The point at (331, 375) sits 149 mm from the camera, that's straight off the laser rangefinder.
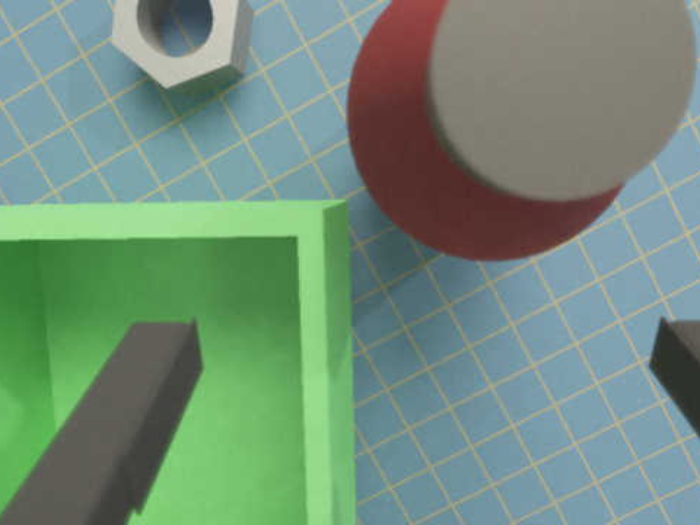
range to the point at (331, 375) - 149 mm
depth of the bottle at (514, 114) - 66 mm
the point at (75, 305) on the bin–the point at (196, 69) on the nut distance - 100 mm
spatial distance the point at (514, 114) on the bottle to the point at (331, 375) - 97 mm
